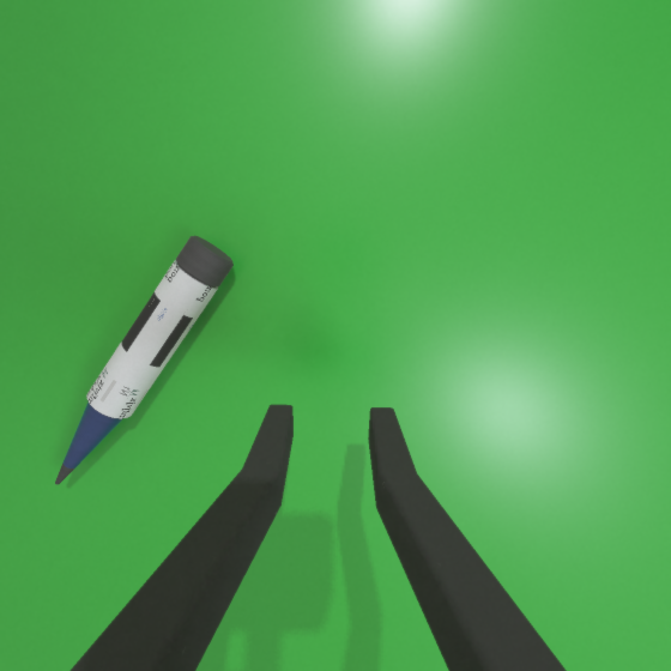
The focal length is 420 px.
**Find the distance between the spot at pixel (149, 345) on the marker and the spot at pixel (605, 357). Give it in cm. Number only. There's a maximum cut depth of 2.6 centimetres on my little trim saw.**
17

